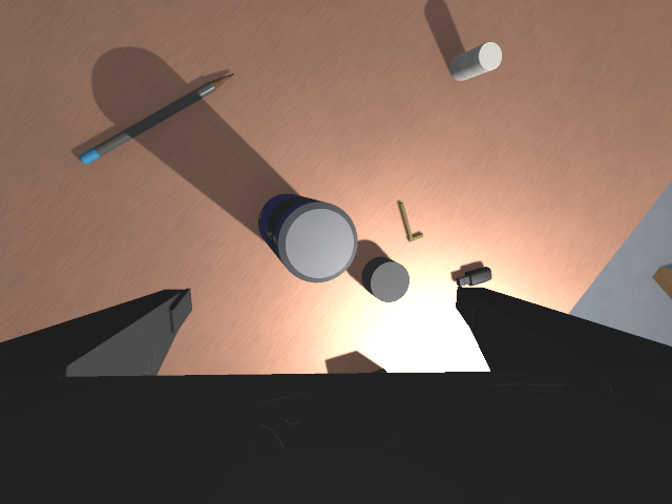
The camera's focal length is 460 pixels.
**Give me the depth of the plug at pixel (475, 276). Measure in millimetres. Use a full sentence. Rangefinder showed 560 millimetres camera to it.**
The distance from the camera to the plug at pixel (475, 276) is 560 millimetres.

